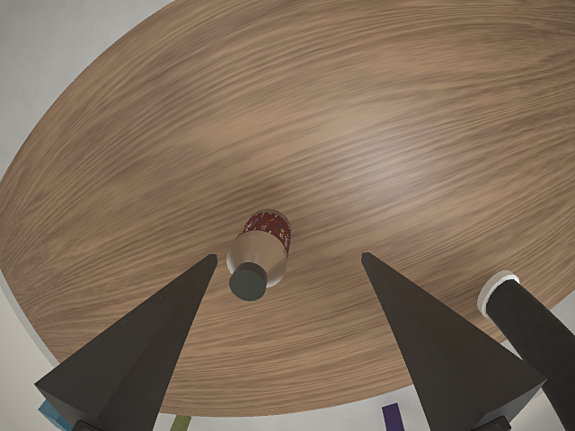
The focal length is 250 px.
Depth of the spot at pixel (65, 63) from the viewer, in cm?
101.3 centimeters
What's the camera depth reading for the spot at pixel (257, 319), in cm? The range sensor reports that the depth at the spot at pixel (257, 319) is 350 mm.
35 centimeters
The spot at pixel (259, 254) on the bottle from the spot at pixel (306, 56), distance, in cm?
21.8 centimeters
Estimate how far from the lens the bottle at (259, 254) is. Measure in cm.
20.5 centimeters
